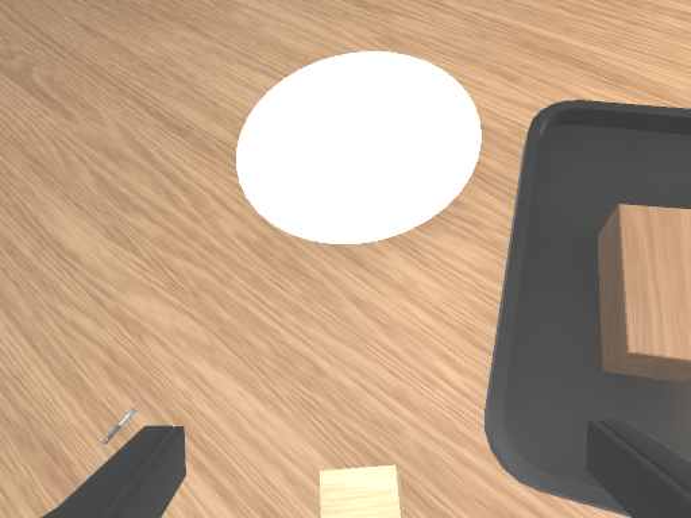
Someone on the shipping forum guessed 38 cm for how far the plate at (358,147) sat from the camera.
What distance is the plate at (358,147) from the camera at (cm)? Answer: Roughly 34 cm
